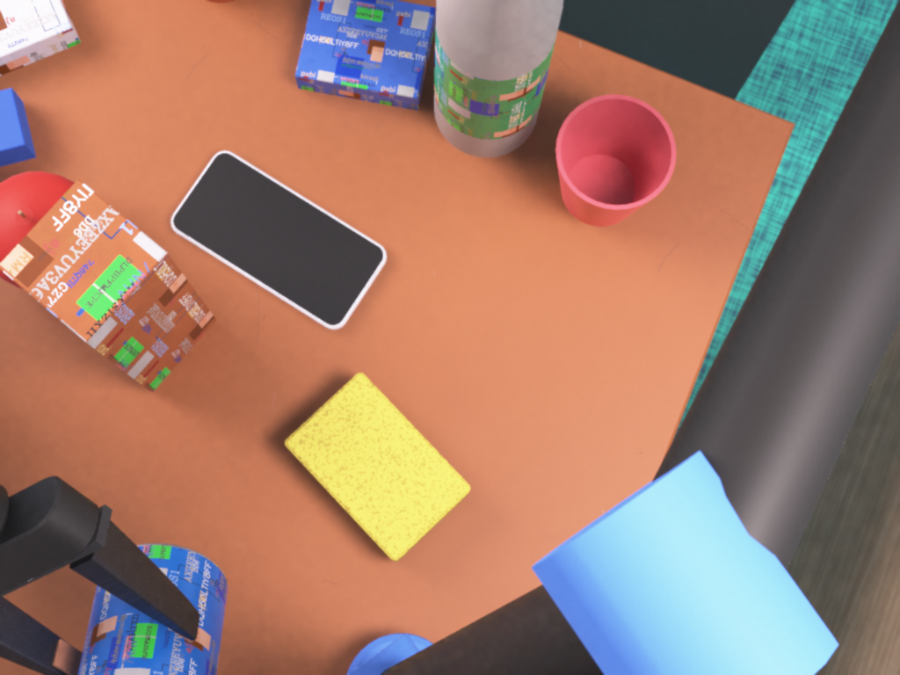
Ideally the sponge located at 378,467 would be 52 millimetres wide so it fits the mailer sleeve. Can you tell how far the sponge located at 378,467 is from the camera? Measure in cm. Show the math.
Real size ≈ 7.1 cm
Edge pixels: (338, 503), (417, 430)
Size in pixels = sqrt((417 - 338)^2 + (503 - 430)^2) = 108 px
Focal length ≈ 1380 px
Depth = focal length * real size / size in pixels = 1380 * 7.1 / 108 = 90.7 cm
